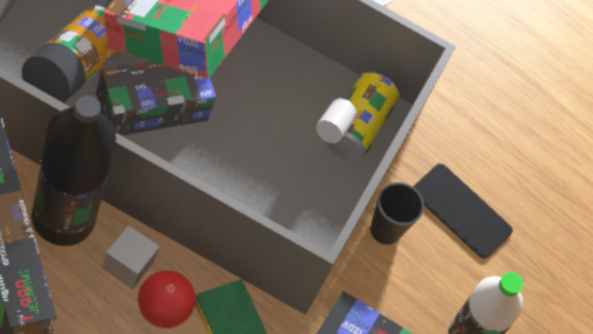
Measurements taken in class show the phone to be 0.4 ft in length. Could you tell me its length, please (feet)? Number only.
0.4
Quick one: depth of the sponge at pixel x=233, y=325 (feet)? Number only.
6.6
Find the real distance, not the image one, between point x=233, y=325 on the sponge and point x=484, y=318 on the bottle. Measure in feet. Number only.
0.9
